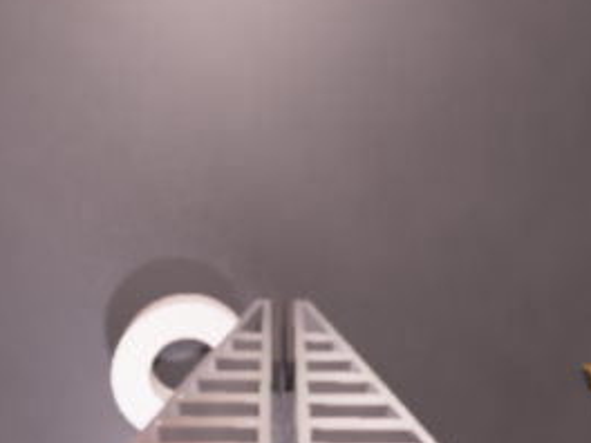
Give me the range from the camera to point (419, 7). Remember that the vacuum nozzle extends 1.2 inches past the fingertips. 10 inches
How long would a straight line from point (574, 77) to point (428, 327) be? 6 inches
